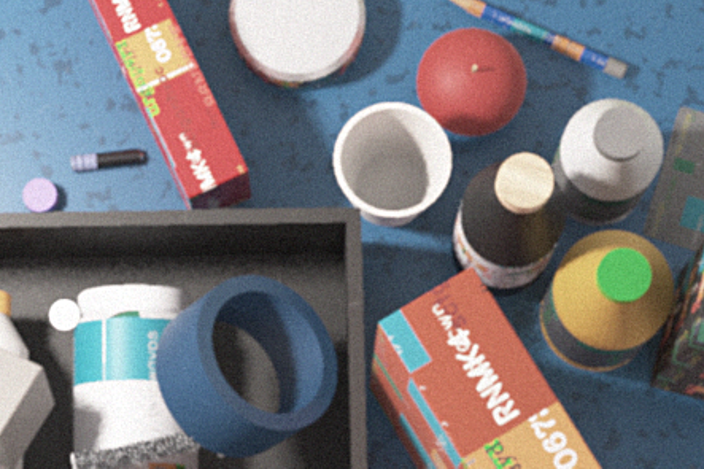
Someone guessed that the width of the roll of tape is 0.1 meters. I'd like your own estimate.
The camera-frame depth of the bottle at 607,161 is 1.63 meters.
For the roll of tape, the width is 0.11 meters.
